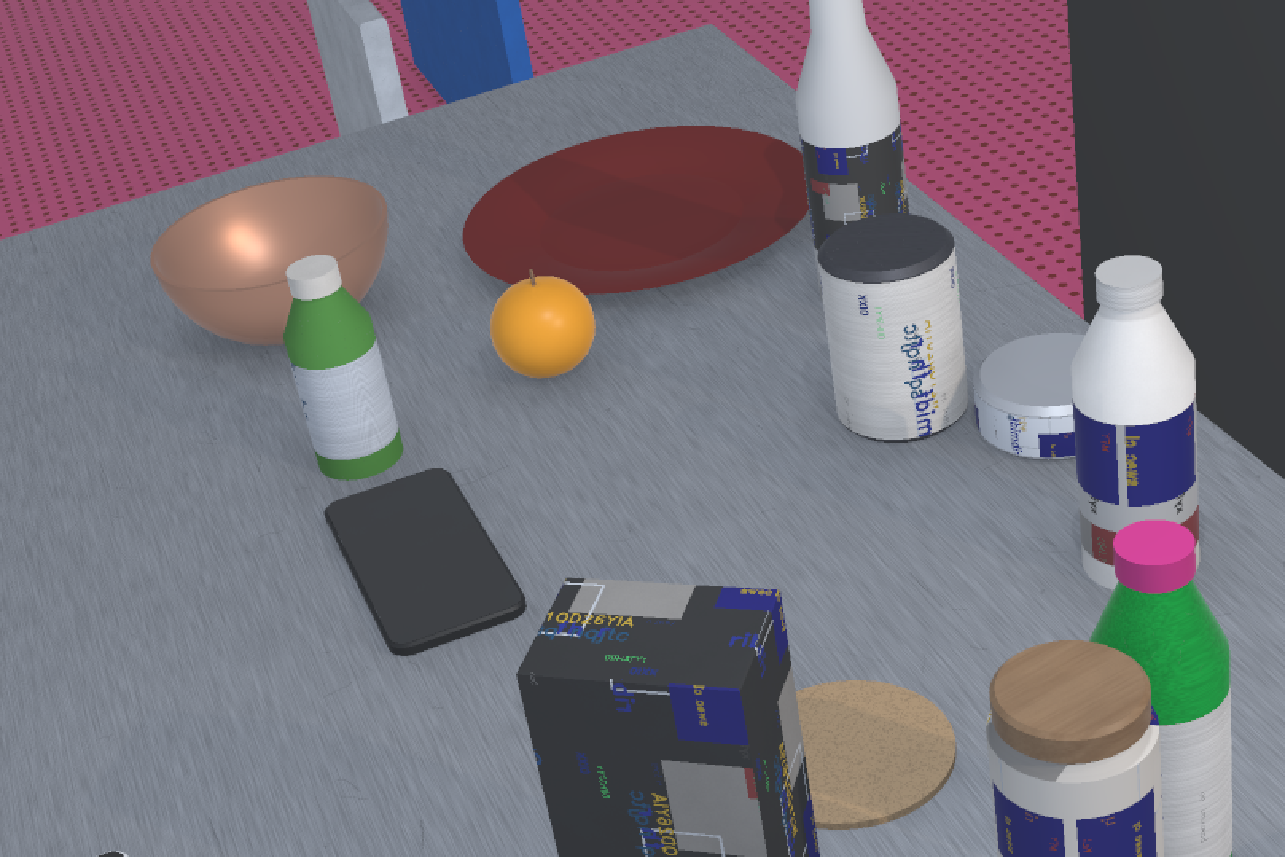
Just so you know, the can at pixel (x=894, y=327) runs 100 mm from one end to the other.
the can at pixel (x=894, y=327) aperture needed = 58 mm
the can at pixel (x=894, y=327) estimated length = 100 mm
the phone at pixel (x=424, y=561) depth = 968 mm
